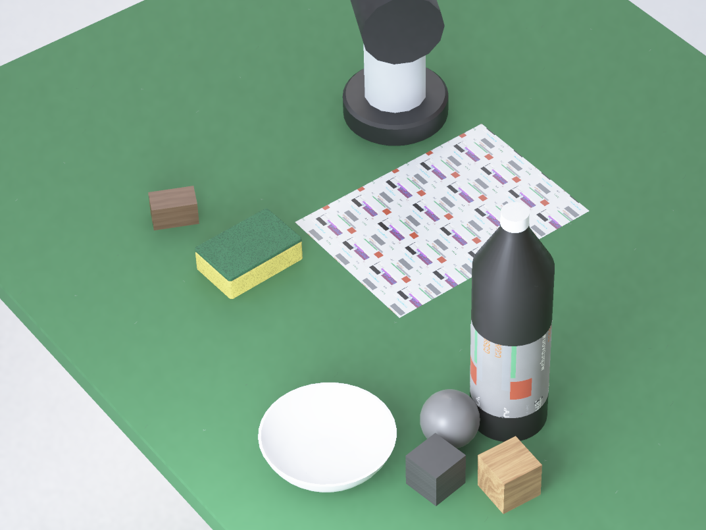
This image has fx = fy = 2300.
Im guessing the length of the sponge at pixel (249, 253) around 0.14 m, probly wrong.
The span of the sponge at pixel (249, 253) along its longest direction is 0.12 m.
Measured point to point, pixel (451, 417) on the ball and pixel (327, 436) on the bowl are 0.15 m apart.
